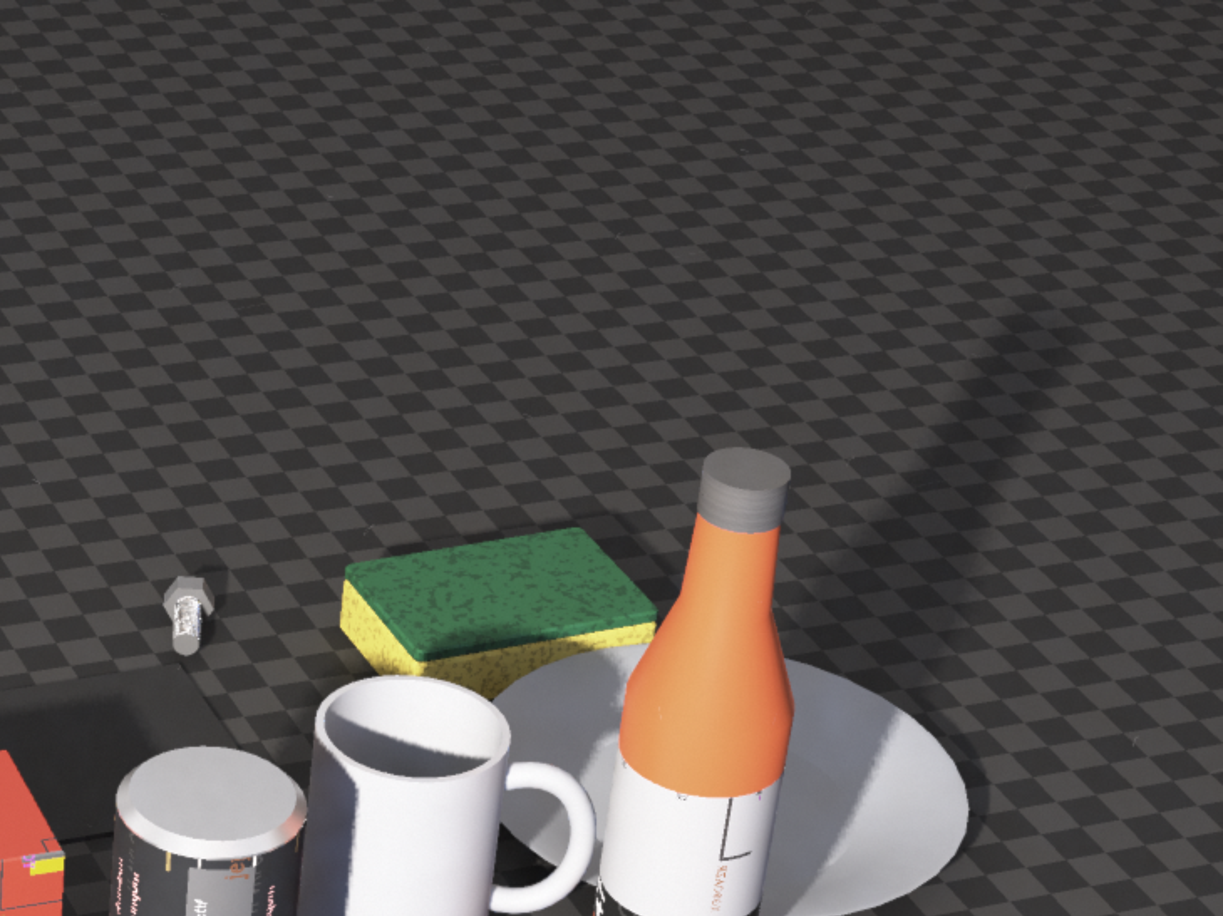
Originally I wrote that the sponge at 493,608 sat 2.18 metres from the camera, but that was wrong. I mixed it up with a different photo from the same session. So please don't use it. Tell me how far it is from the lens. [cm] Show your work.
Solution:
Real size ≈ 12.5 cm
Endpoints: (353, 642), (644, 595)
Apparent size = √((644 − 353)² + (642 − 595)²) = 295 px
Focal length ≈ 3800 px
Distance = focal length × real size ÷ apparent size = 3800 × 12.5 ÷ 295 = 161.0 cm
